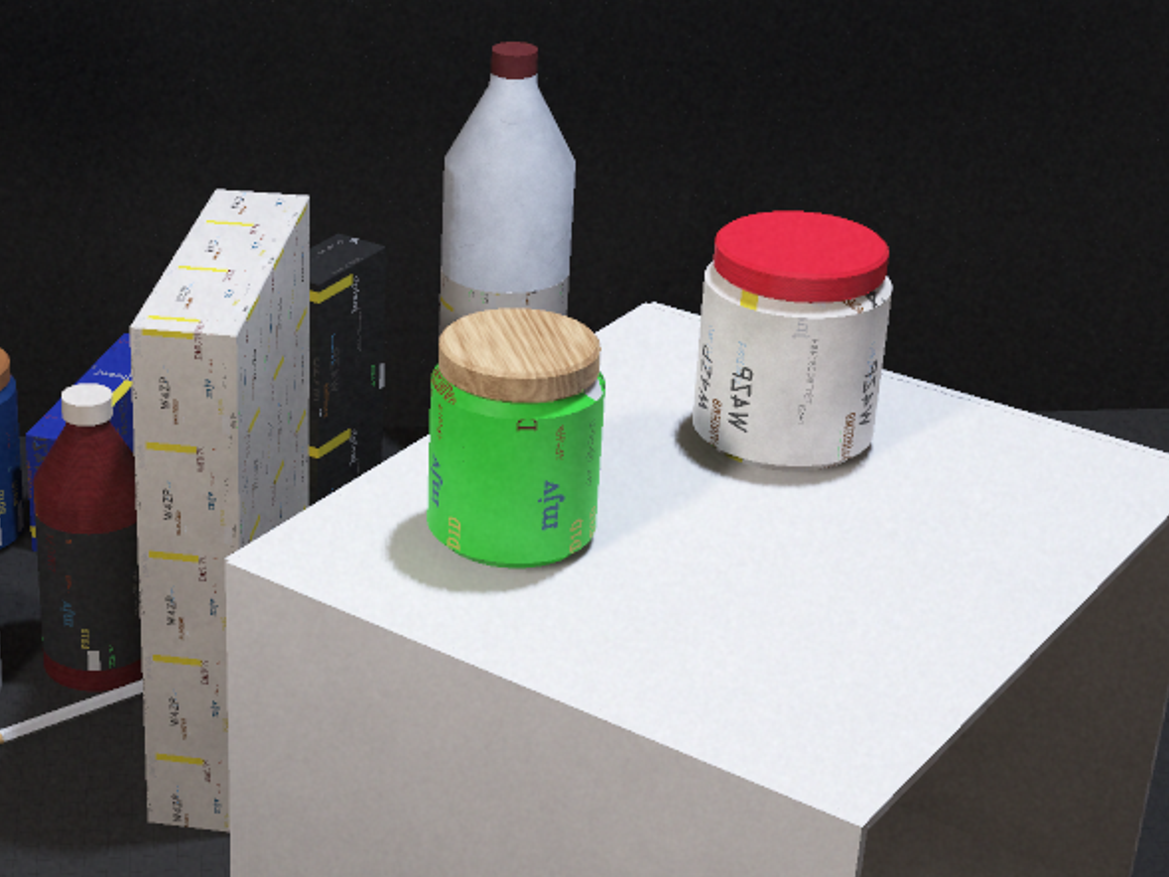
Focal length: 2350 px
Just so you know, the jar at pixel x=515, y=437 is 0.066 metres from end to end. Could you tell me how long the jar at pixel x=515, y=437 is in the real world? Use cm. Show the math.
Real size = 6.6 cm, as given
Answer: 6.6 cm
